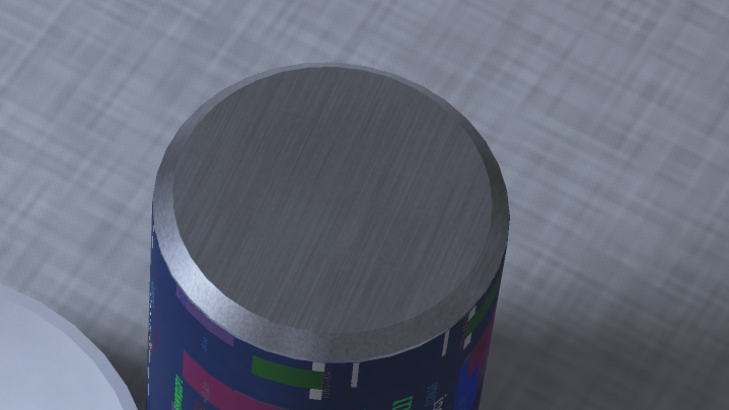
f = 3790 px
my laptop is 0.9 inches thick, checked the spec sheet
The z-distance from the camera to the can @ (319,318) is 30.1 inches.
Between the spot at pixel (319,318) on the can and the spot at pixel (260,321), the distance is 0.5 inches.
